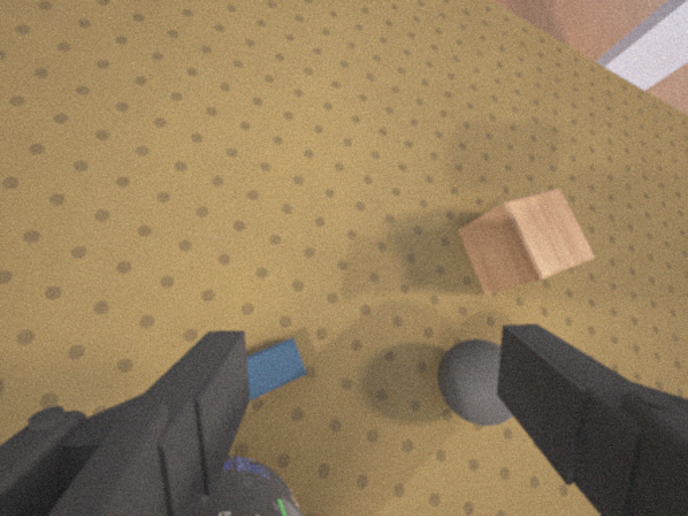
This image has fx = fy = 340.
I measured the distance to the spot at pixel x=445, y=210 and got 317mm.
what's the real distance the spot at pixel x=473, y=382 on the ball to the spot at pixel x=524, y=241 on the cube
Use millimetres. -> 110mm
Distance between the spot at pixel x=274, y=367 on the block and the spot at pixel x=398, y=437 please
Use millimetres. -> I get 105mm.
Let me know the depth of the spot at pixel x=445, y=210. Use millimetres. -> You said it's 317mm.
